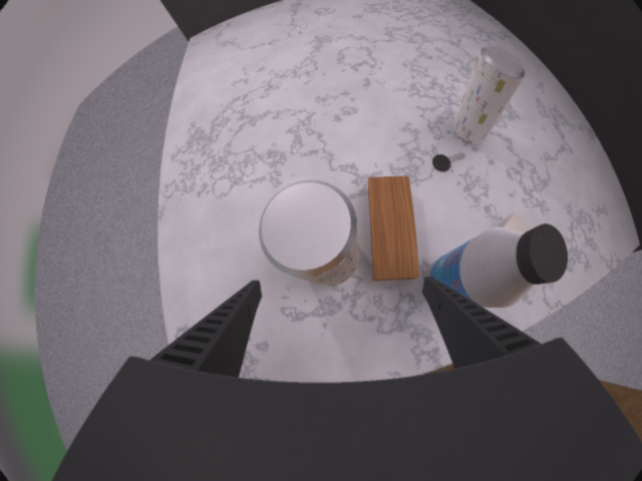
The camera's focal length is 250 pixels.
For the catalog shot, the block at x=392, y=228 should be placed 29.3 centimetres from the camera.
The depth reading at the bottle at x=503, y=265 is 11 centimetres.
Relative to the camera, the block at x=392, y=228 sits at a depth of 23.7 centimetres.
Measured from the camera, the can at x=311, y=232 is 15.1 centimetres away.
